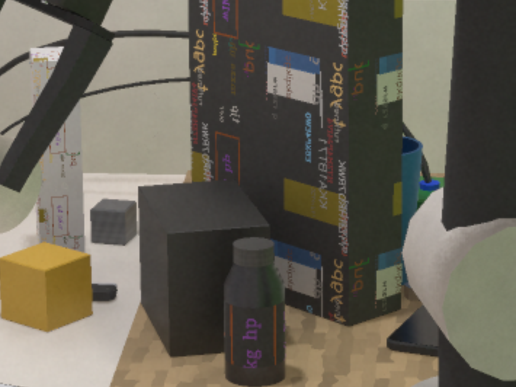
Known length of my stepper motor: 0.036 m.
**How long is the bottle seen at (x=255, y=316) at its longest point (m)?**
0.11 m

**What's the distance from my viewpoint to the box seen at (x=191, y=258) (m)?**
1.82 m

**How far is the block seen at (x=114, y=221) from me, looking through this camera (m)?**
2.1 m

